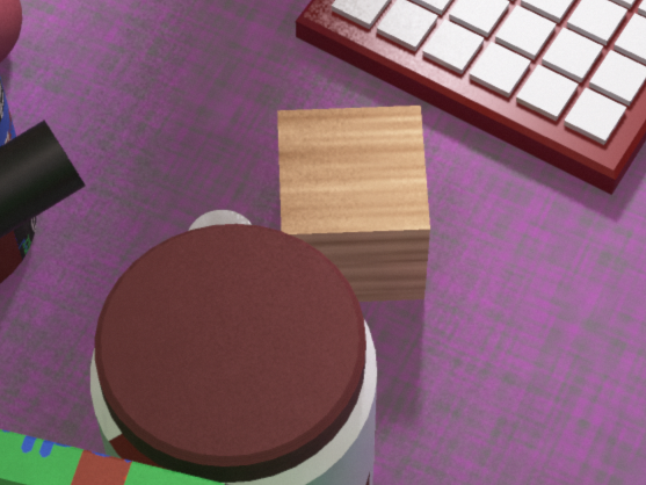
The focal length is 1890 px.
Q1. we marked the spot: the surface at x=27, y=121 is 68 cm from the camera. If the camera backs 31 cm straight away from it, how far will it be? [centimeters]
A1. It works out to 99 cm.

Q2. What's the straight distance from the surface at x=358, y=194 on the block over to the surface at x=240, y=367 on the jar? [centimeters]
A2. A straight line from the surface at x=358, y=194 on the block to the surface at x=240, y=367 on the jar would be 12 cm long.

